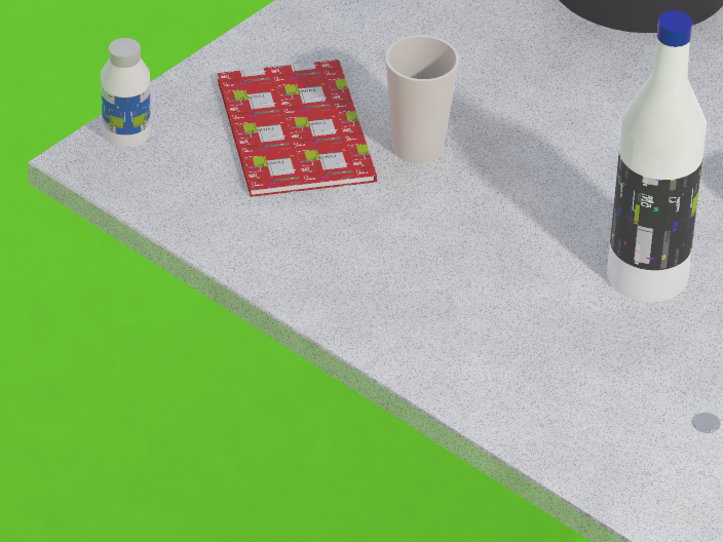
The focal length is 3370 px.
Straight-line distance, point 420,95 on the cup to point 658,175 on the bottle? about 29 cm
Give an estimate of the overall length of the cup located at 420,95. about 13 cm
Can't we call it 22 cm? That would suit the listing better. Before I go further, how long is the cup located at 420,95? about 13 cm
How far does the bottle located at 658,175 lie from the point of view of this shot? about 303 cm
